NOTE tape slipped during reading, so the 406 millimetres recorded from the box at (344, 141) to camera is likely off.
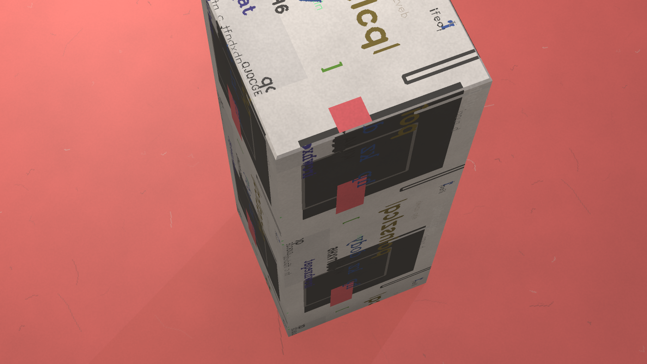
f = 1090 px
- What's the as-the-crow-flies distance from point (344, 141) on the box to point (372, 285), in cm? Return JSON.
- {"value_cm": 16.8}
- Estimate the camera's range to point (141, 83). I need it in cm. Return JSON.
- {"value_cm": 55.1}
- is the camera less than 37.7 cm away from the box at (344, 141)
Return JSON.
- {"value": true}
